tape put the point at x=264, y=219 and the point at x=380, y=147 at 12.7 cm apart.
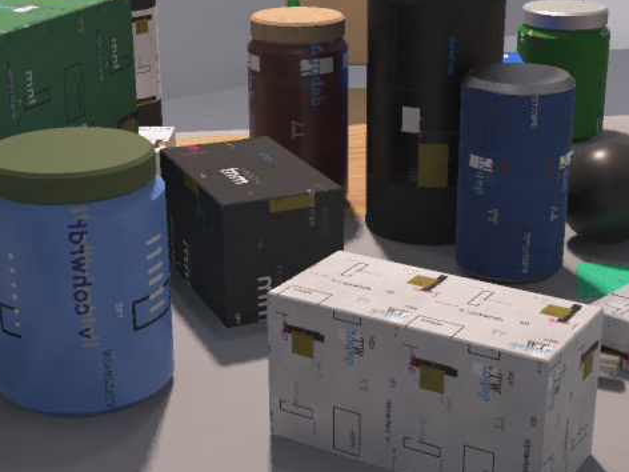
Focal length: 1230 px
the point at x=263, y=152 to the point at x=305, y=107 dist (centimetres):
7.6
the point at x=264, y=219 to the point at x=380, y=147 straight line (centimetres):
12.7
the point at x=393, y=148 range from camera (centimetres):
65.2
